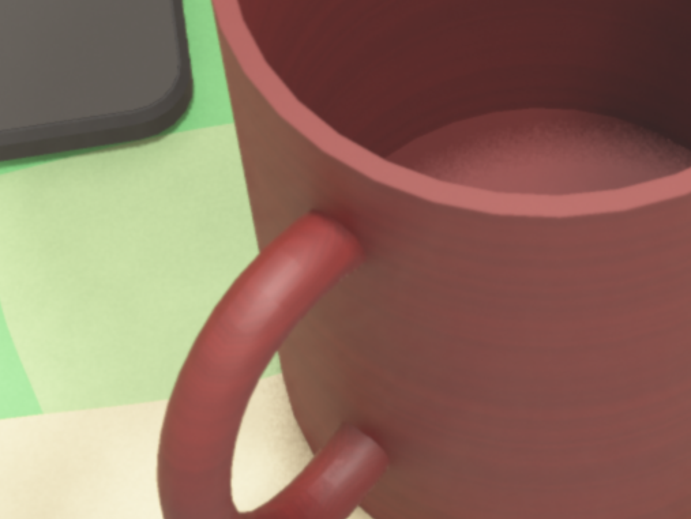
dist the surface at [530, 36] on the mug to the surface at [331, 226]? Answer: Estimated: 108 millimetres.
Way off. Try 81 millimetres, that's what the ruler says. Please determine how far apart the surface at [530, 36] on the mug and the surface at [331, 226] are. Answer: I get 81 millimetres.
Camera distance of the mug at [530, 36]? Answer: 309 millimetres.
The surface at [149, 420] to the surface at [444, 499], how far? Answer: I get 45 millimetres.
